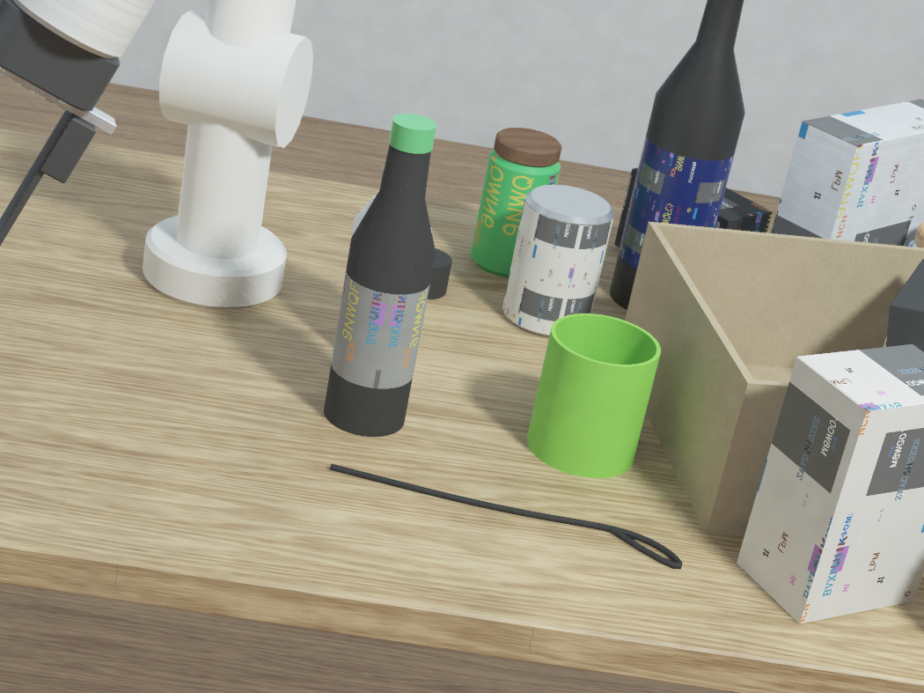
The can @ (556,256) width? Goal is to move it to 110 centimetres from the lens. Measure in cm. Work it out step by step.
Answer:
Depth ~ 143.0 cm
Edge pixels: (514, 251), (600, 271)
Apparent size = sqrt((600 - 514)**2 + (271 - 251)**2) = 88 px
Focal length ~ 1750 px
True size = depth * apparent size / focal length = 143.0 * 88 / 1750 = 7.2 cm
